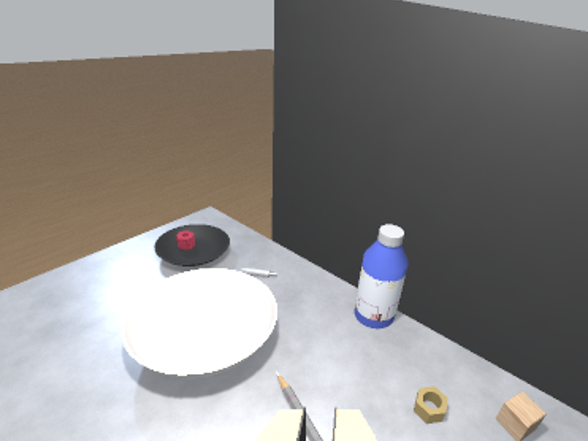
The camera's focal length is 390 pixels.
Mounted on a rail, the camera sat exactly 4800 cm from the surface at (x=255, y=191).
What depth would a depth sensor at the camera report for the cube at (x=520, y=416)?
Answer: 36.1 cm
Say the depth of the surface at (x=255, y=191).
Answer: Roughly 214.9 cm. The 4800 cm figure must have the wrong number or unit.
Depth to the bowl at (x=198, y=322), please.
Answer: 50.6 cm
